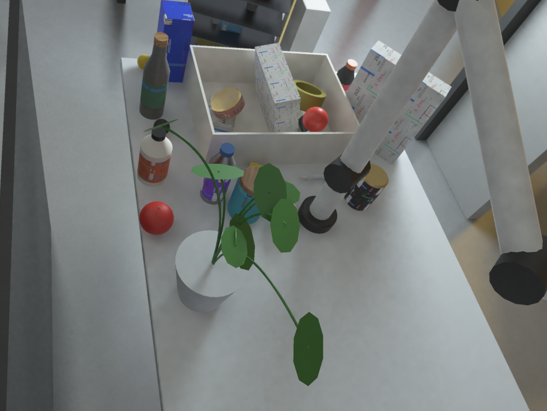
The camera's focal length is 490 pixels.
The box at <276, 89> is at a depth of 46.5 in.
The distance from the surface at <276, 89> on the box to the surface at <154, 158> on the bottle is 13.7 in.
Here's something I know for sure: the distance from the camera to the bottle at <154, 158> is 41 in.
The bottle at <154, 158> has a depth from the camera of 41 in.
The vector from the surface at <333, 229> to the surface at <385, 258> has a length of 5.8 in.
